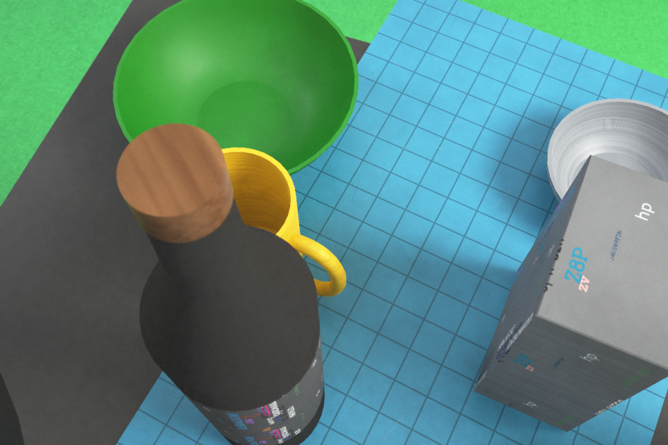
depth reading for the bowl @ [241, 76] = 57 centimetres
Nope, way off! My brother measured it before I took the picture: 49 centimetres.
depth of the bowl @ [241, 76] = 49 centimetres
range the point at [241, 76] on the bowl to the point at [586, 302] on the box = 30 centimetres
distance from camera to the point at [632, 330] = 27 centimetres
